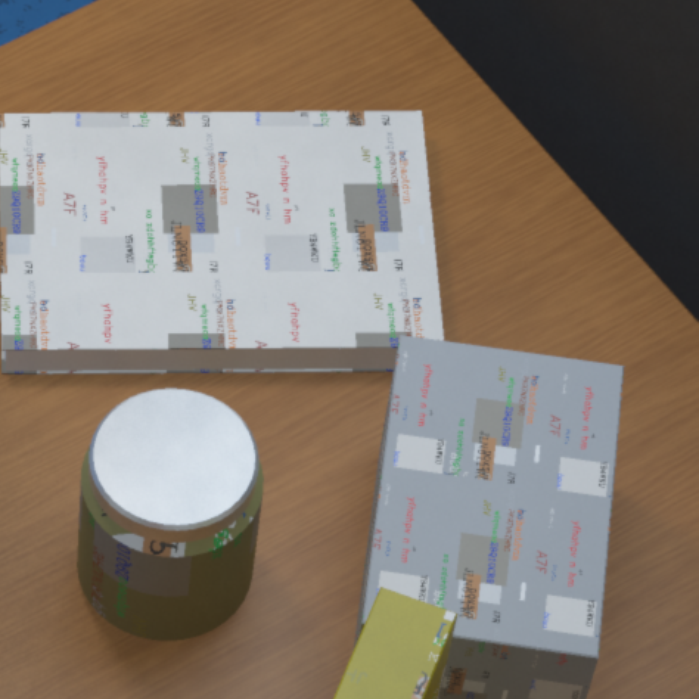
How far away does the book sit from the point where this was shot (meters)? 1.82
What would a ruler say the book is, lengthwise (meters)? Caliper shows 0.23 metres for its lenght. 0.23
